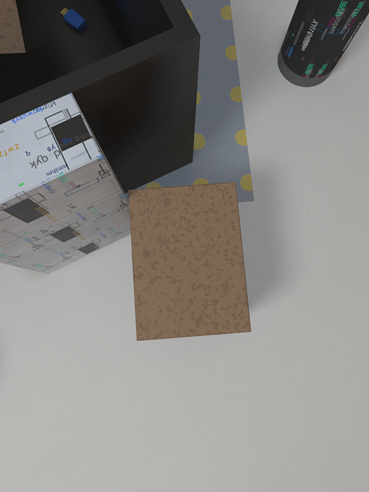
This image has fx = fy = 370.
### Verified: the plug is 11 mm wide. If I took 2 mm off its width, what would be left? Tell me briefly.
Going by the figure you gave, it's 9 mm.

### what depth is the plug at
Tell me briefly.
The camera is 294 mm from the plug.

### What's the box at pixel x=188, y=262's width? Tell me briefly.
58 mm wide.

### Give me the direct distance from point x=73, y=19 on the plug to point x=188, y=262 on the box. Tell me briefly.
I get 229 mm.

